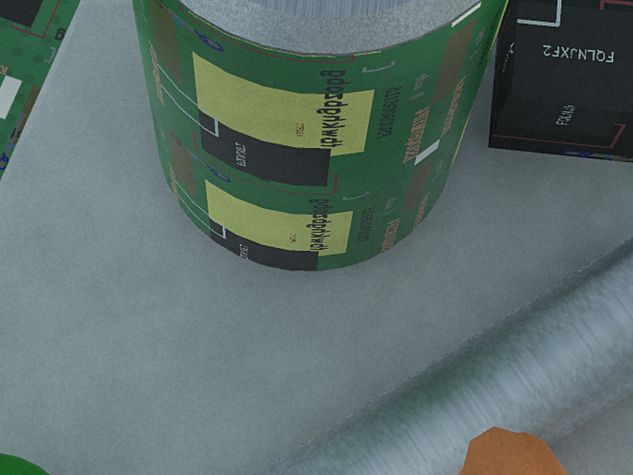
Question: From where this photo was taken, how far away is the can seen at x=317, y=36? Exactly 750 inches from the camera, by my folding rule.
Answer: About 9.2 inches, going by the photo. Is 750 inches a typo?

